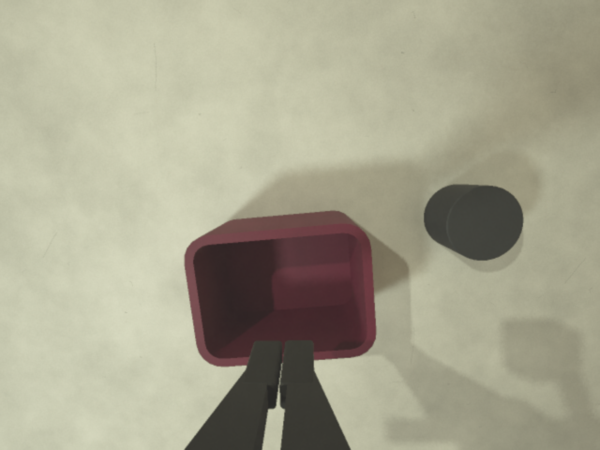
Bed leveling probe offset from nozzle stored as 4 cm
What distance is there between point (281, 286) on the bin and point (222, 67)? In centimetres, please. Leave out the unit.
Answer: 15.7
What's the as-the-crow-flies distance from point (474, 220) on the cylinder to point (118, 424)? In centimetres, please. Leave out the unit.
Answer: 30.6
